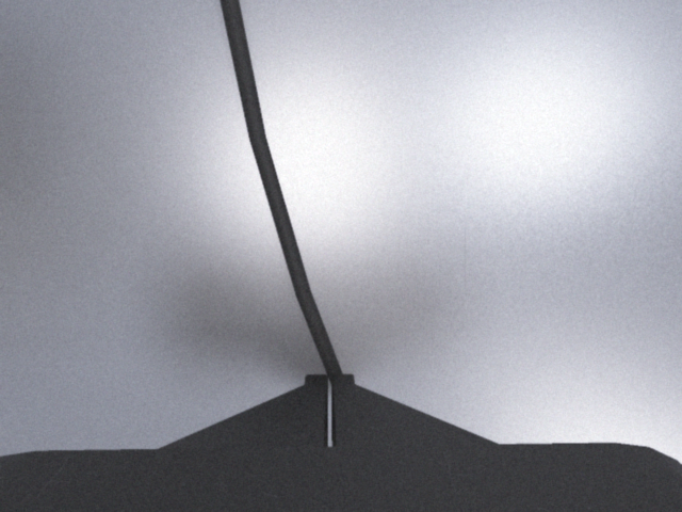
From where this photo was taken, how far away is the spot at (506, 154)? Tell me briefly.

Estimated at 126 mm.

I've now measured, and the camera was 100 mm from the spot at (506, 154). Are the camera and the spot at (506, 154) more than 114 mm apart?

Nope.

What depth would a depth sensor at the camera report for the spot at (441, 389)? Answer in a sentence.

The camera is 114 mm from the spot at (441, 389).

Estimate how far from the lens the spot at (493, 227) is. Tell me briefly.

104 mm.

